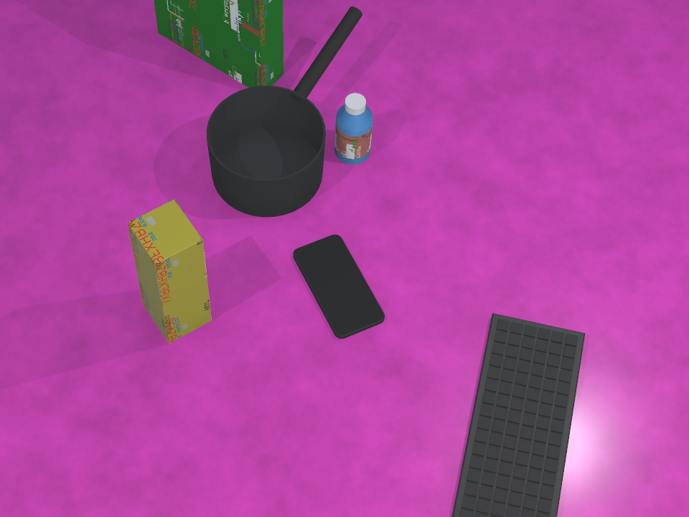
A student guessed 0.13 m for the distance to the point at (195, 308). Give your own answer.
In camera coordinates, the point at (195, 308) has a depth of 1.76 m.
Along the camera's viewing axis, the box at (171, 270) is 1.65 m out.
